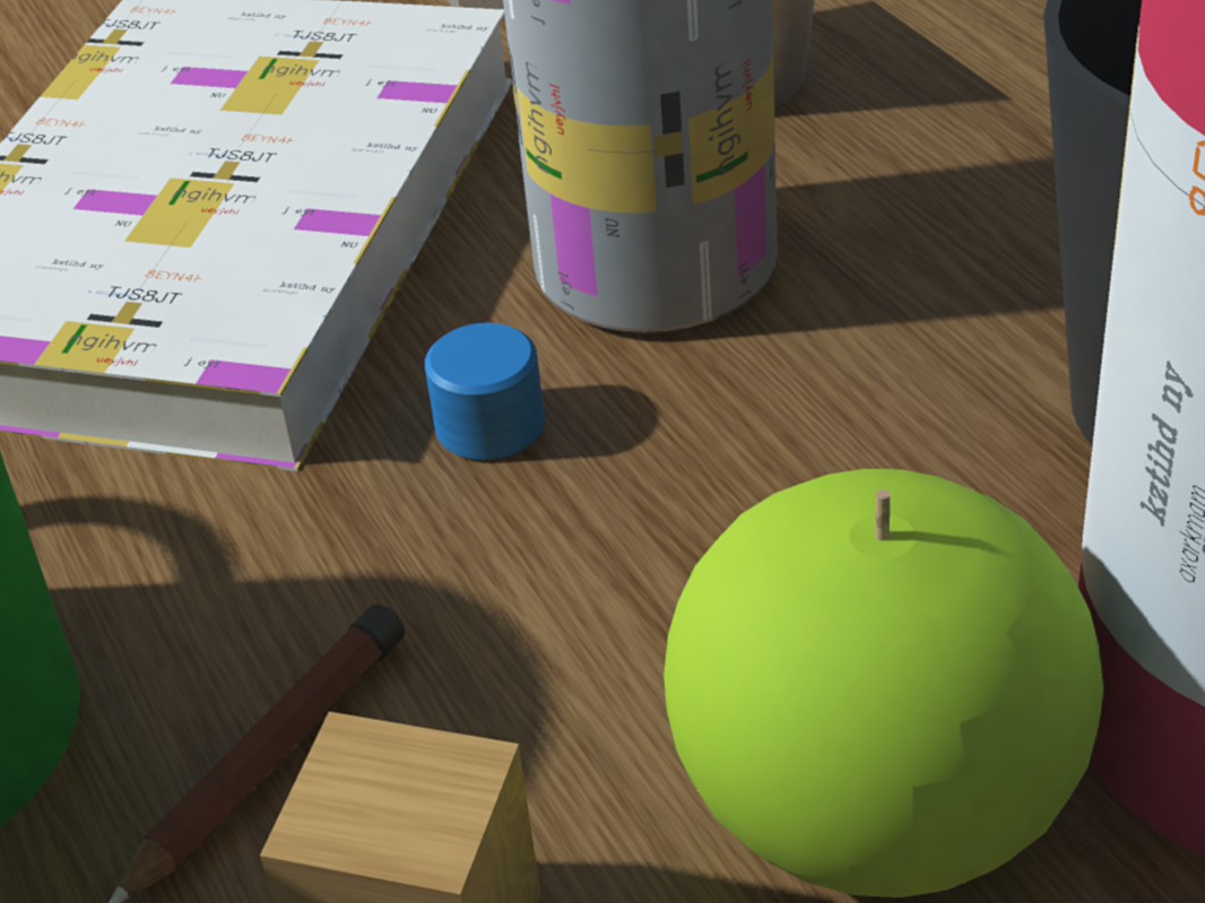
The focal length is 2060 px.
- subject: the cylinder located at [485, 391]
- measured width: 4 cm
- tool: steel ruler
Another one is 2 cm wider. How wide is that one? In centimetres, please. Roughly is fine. 6
